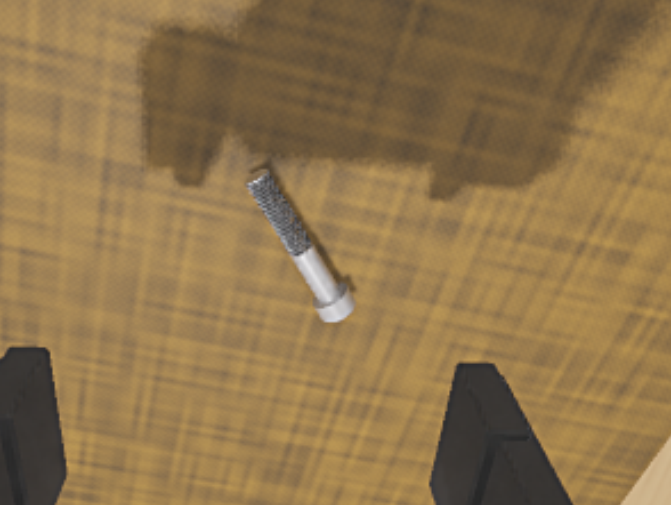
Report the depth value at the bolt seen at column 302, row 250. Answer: 18cm
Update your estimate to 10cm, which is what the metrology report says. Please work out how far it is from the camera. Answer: 10cm
